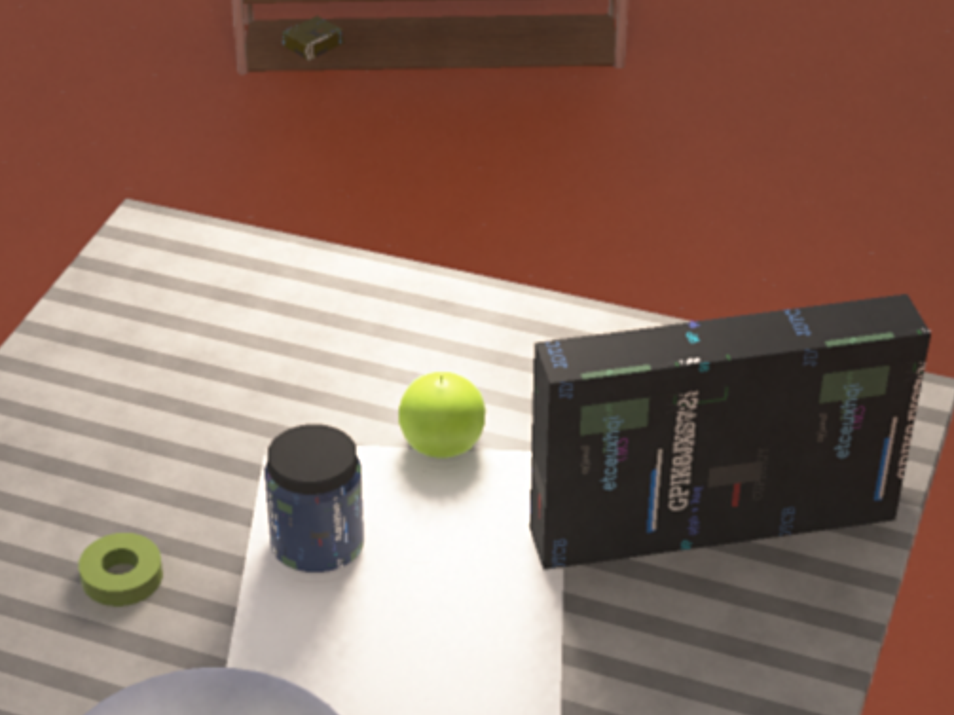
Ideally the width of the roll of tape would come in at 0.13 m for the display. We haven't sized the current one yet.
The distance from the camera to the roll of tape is 1.78 m.
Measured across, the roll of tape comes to 0.07 m.
